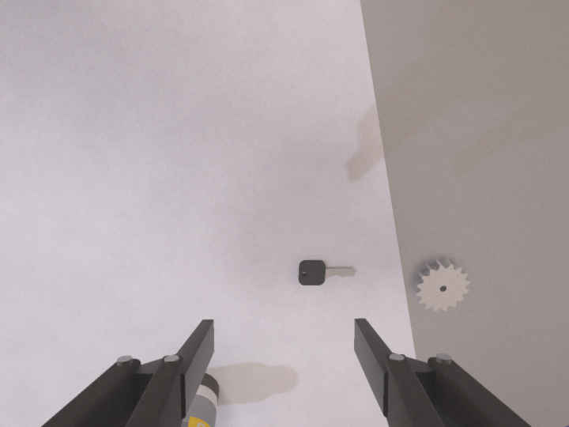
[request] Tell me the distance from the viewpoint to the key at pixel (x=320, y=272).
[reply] 12.2 inches
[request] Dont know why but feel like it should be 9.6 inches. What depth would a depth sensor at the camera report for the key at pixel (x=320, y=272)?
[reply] 12.2 inches
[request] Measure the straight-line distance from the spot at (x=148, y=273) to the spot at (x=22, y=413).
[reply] 7.8 inches
